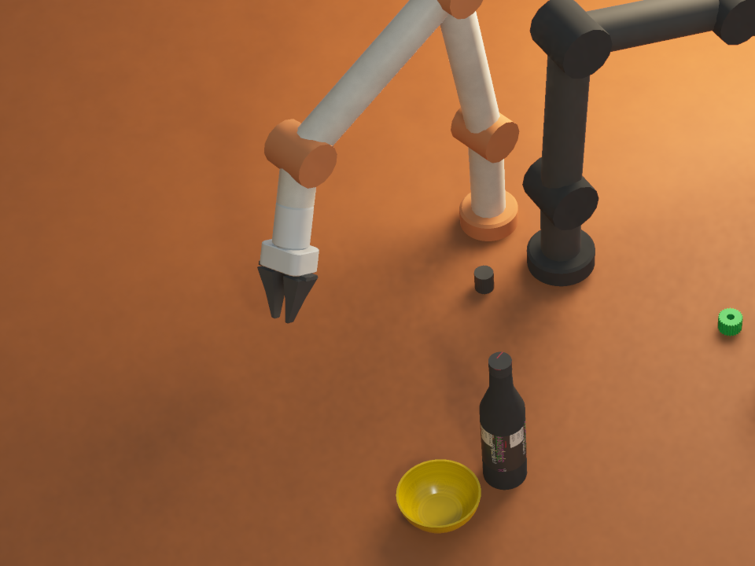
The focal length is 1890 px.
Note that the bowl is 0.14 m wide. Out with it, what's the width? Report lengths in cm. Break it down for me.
Real span = 14.0 cm, as given
No estimate is needed, so the answer is 14.0 cm.
